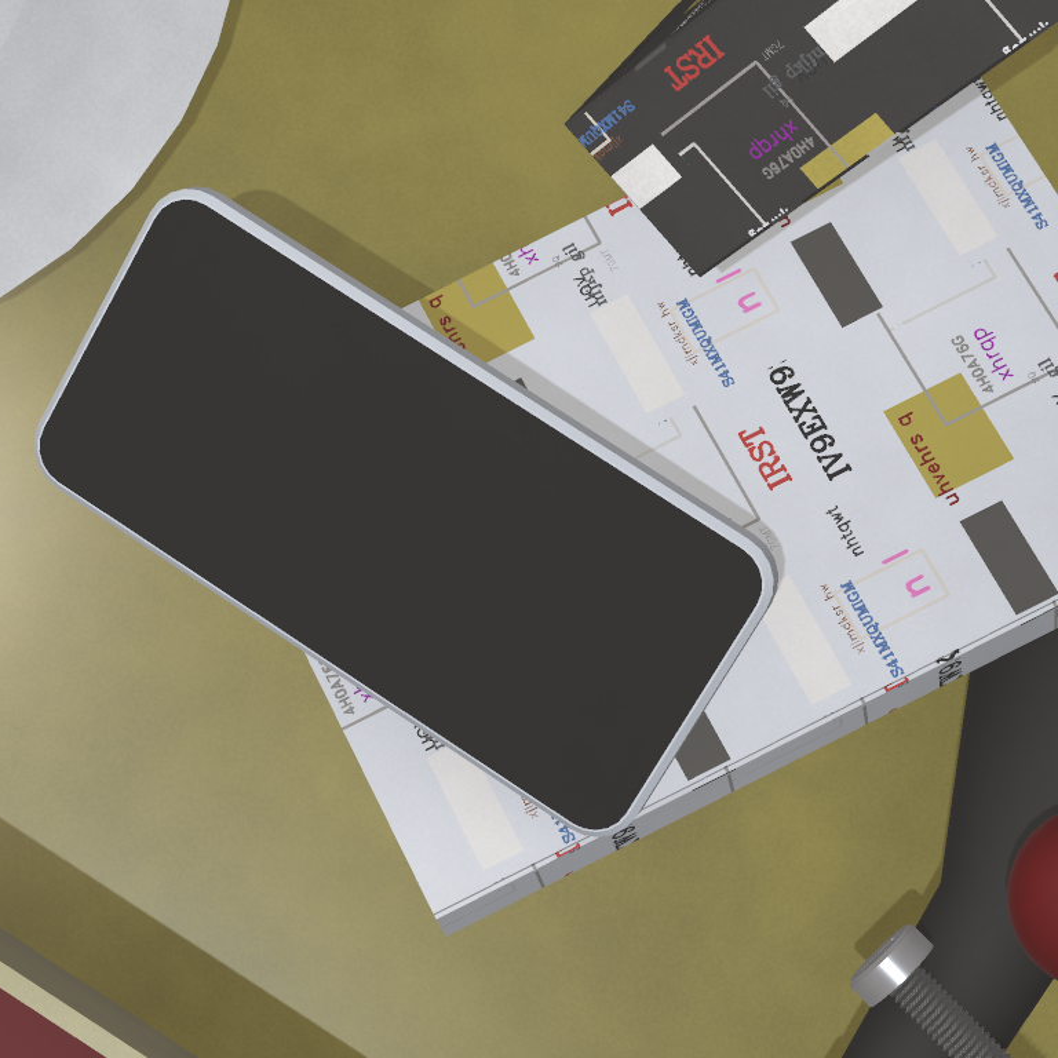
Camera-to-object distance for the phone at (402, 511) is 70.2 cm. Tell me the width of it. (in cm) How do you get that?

Depth ≈ 70.2 cm (as stated)
Opposite edges: (305, 652), (488, 365)
Size in pixels = √((488 − 305)² + (652 − 365)²) = 340 px
Focal length ≈ 3390 px
Real size = depth × size in pixels / focal length = 70.2 × 340 / 3390 = 7.0 cm
